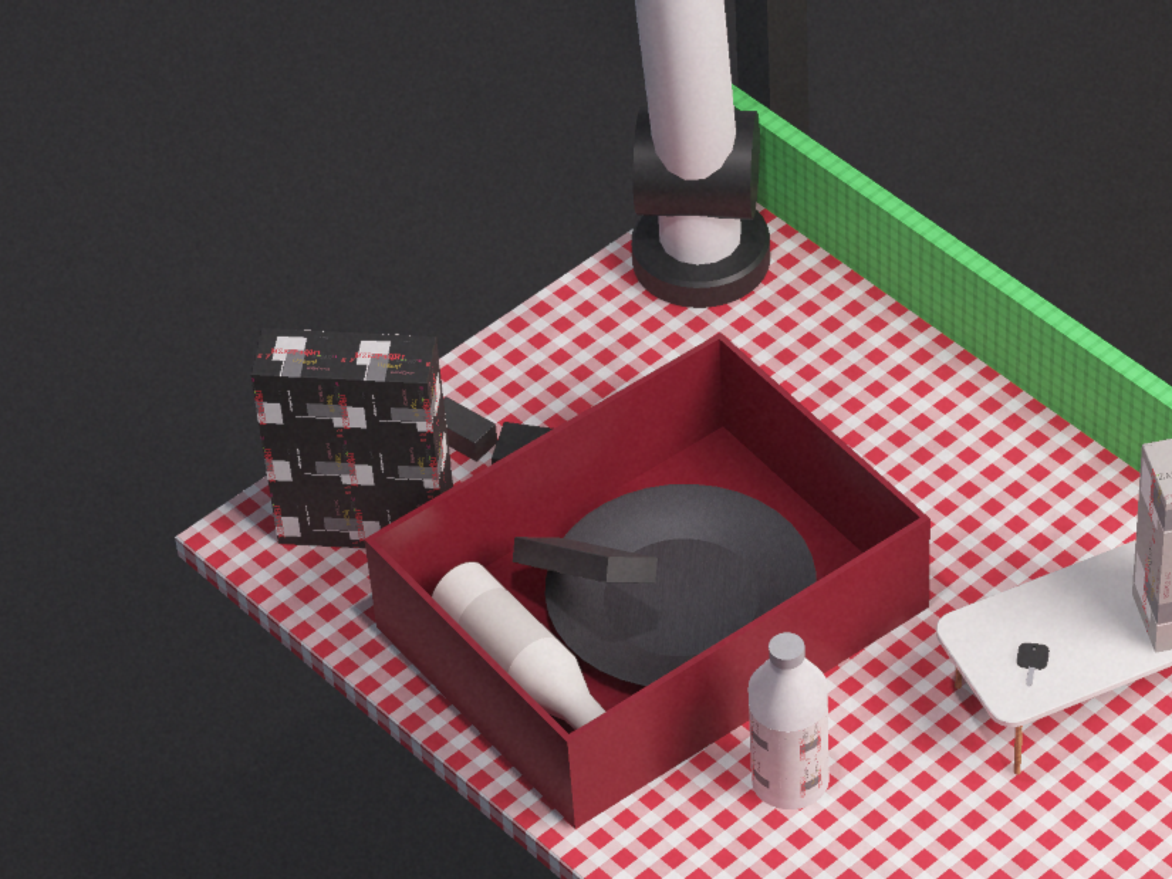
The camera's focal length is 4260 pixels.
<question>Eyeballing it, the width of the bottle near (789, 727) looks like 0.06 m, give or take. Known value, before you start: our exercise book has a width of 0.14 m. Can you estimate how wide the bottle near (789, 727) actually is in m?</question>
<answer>My estimate is 0.07 m.</answer>
